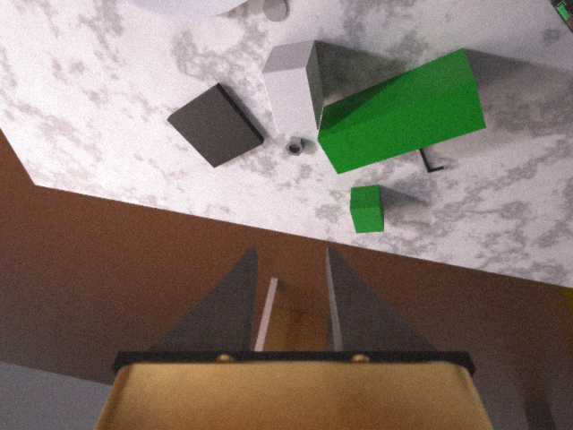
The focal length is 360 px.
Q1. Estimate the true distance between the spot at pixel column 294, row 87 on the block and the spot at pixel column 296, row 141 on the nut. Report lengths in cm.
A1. 10.1 centimetres.

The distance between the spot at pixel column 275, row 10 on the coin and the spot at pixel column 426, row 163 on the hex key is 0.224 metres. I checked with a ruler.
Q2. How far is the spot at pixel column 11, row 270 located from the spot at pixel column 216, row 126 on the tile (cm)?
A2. 256.3 centimetres.

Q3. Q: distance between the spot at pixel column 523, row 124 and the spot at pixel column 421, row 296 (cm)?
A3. 149.5 centimetres.

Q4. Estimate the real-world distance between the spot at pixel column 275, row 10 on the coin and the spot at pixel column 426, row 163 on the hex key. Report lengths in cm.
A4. 22.4 centimetres.

